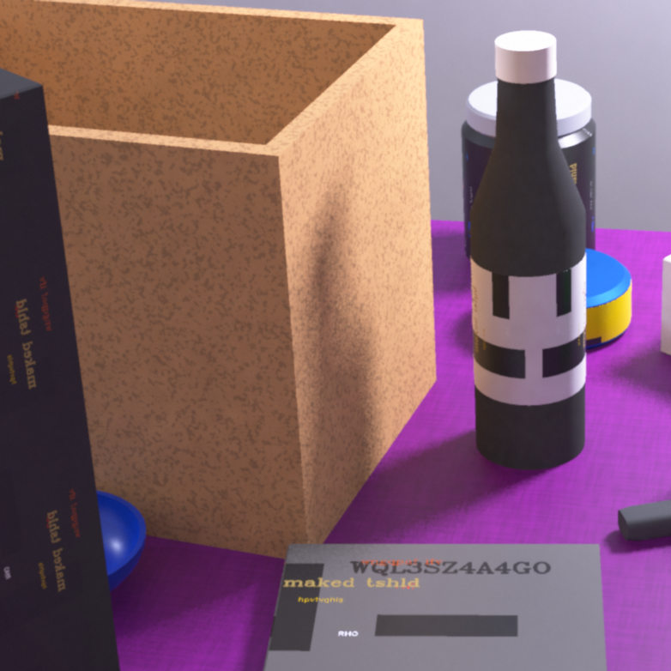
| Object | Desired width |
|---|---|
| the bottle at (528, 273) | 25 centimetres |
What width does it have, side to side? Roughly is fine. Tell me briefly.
Close to 6 centimetres.
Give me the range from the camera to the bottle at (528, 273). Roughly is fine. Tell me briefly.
99 centimetres from the camera.
